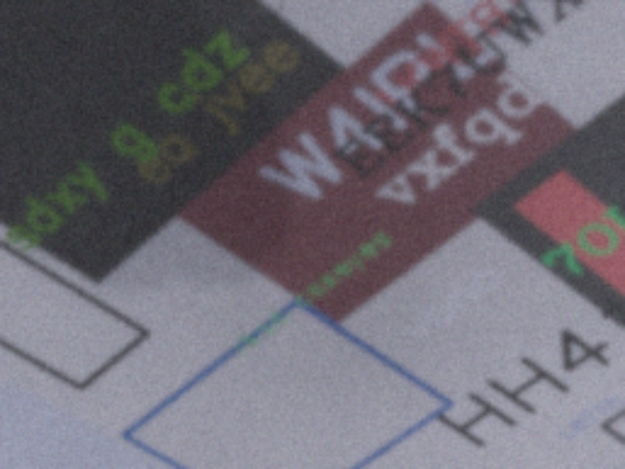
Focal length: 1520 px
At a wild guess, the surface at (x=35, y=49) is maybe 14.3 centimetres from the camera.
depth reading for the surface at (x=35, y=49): 12.5 centimetres
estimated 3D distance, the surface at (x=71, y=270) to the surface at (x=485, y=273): 3.9 centimetres
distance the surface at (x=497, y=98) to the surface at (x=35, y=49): 3.9 centimetres
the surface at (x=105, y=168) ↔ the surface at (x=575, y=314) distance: 4.8 centimetres
